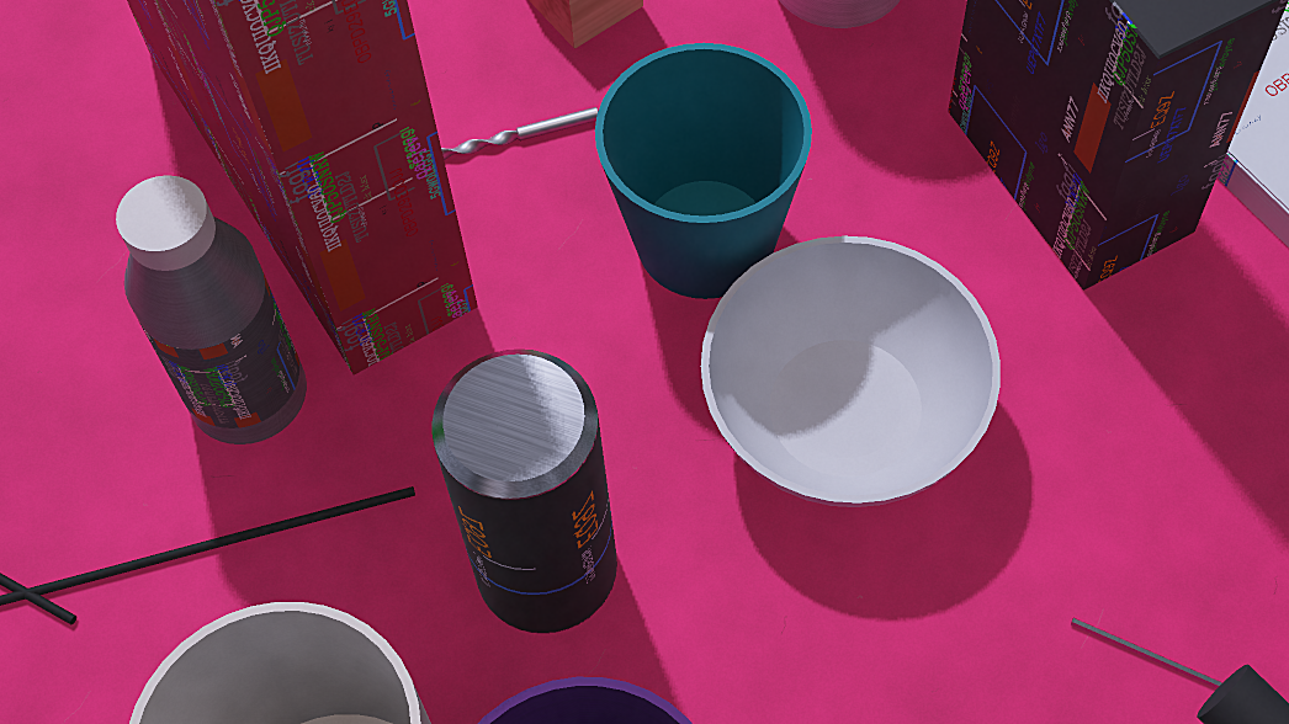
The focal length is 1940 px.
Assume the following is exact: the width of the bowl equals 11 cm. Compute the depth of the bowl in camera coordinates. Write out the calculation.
Physical span = 11.0 cm (given)
Edge pixels: (749, 269), (950, 471)
Span in the image = √((950 − 749)² + (471 − 269)²) = 285 px
Distance from the camera = focal length × physical span ÷ span in the image = 1940 × 11.0 ÷ 285 = 74.9 cm
